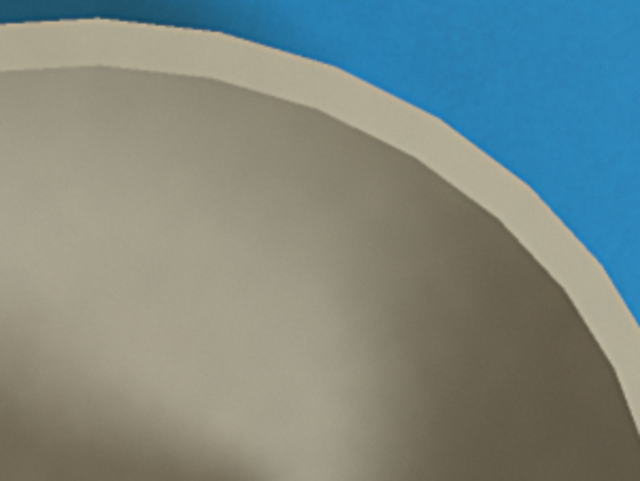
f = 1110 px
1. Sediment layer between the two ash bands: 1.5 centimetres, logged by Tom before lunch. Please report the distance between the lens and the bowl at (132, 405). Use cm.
Roughly 10.3 centimetres.
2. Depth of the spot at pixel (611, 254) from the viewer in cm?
Roughly 10.4 centimetres.
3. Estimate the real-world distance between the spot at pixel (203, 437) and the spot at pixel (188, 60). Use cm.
Roughly 4.5 centimetres.
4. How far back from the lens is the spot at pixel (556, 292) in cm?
Roughly 7.9 centimetres.
